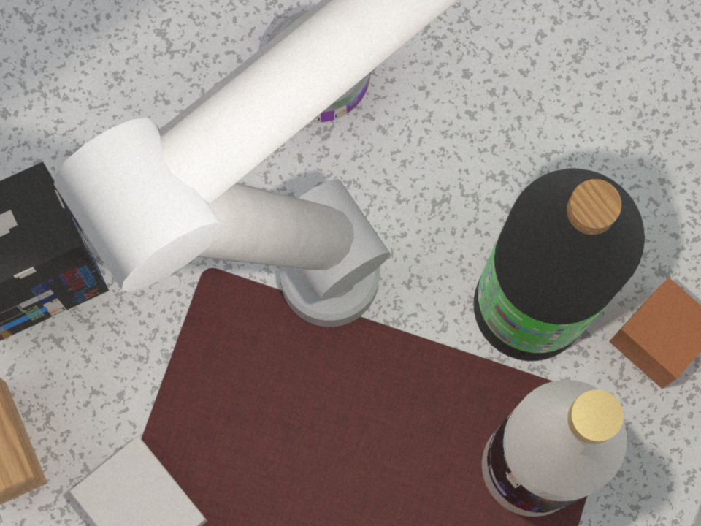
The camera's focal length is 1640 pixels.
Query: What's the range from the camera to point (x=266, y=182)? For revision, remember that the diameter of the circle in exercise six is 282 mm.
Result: I'd say 1295 mm.
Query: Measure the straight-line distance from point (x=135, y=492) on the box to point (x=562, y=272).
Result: Estimated: 387 mm.
